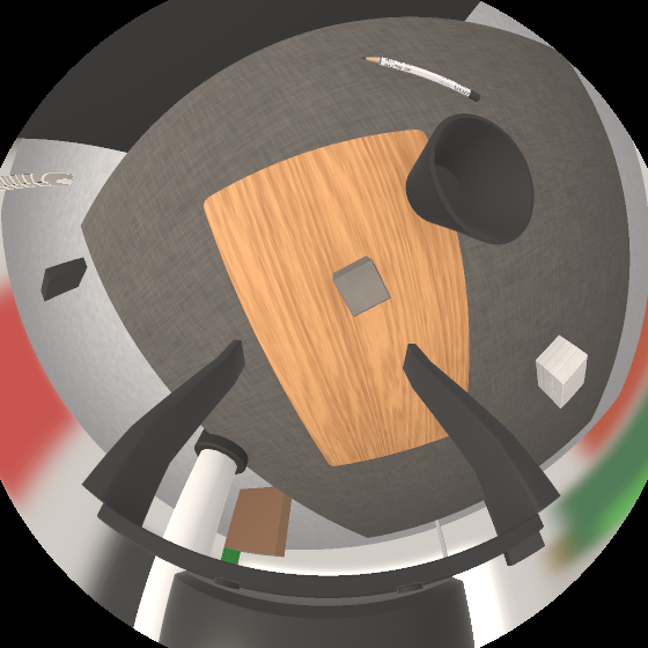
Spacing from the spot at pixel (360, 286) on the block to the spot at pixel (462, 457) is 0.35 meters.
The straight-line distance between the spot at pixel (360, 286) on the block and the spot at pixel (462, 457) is 0.35 meters.
